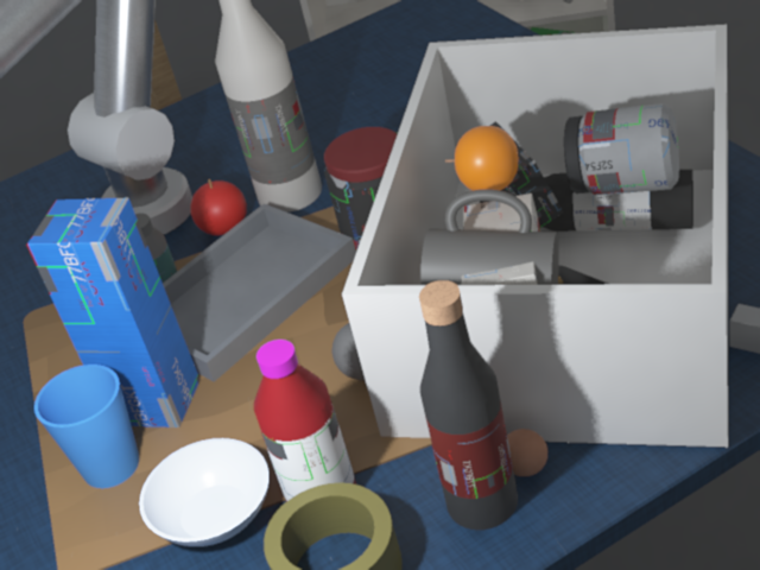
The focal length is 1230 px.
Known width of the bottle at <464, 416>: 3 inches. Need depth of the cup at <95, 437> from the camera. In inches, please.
54.5
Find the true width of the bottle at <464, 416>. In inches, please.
3
